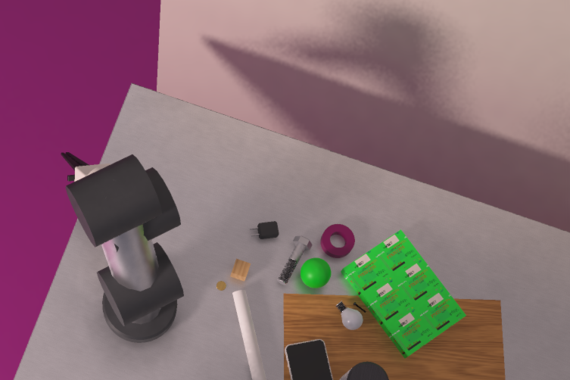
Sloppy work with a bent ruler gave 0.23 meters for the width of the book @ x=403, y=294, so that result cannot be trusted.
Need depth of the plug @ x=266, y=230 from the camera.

approx. 1.96 meters

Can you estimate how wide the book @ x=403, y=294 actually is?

approx. 0.2 meters

